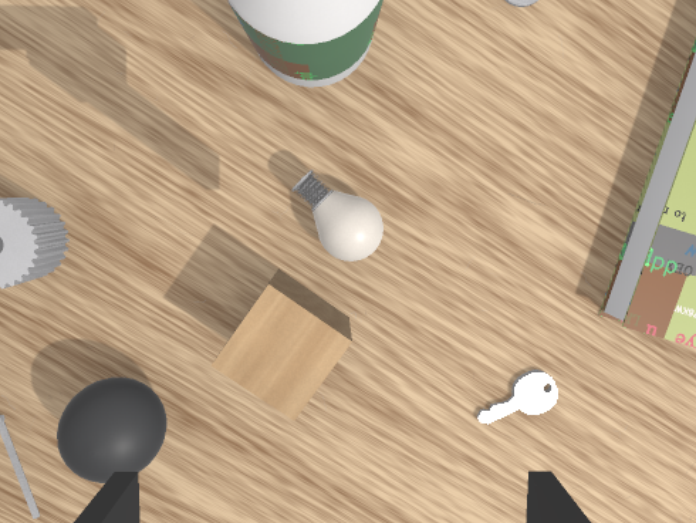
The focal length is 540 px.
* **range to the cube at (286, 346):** 19.6 centimeters
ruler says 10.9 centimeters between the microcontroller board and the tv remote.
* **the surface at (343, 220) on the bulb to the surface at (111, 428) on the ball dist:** 11.4 centimeters
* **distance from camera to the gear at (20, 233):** 20 centimeters
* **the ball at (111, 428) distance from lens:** 19.8 centimeters
